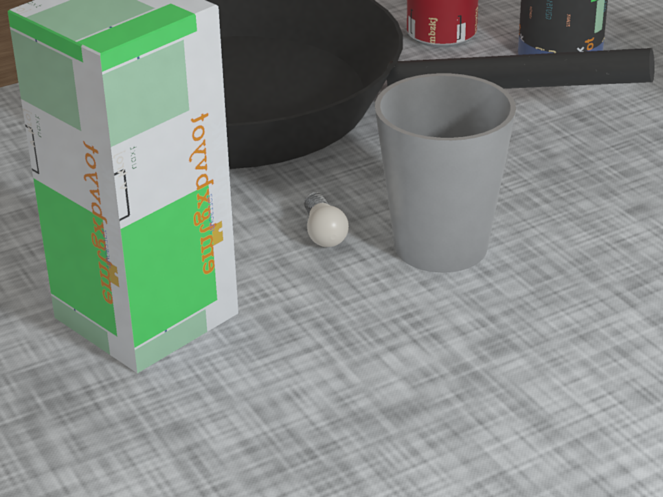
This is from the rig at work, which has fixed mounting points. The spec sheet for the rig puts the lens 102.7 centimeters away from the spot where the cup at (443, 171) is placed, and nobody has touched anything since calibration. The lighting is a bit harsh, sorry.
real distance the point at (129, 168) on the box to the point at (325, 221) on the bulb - 22.5 centimeters
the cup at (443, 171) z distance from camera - 102.7 centimeters
